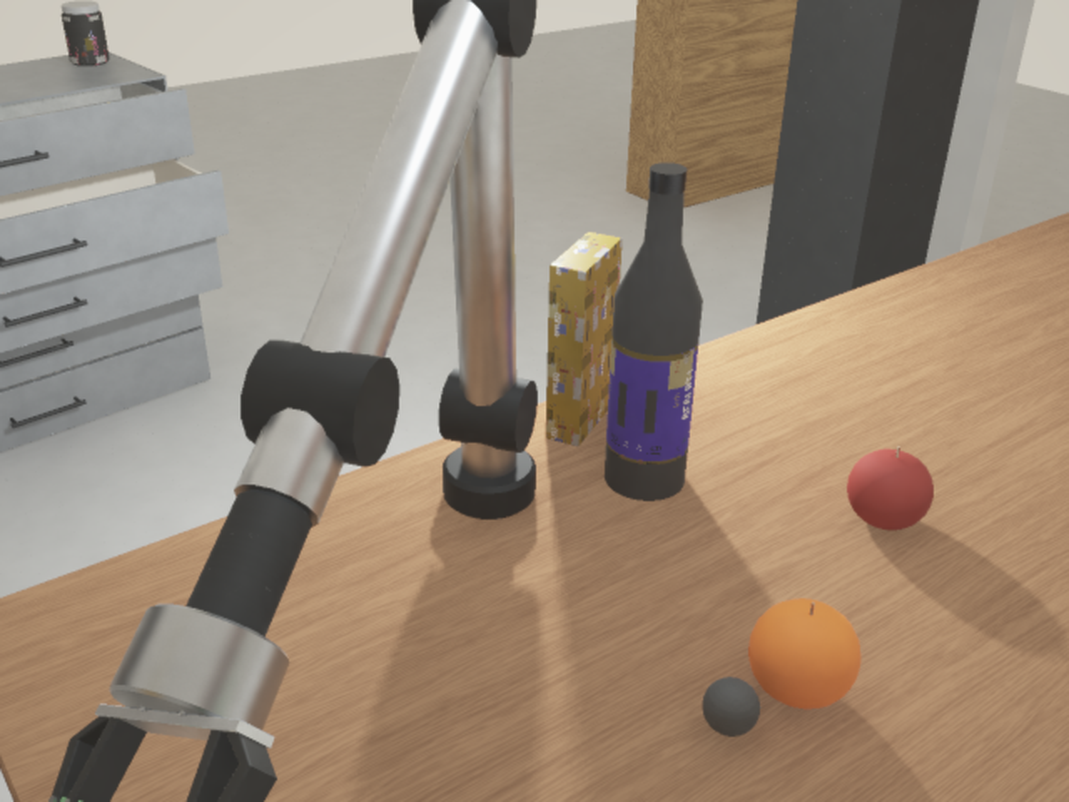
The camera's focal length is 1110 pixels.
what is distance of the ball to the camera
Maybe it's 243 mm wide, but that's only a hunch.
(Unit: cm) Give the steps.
Actual span ≈ 3.8 cm
Edge pixels: (702, 706), (759, 706)
Span in pixels = 759 - 702 = 57 px
Distance = focal length × actual span / span in pixels = 1110 × 3.8 / 57 = 74.0 cm
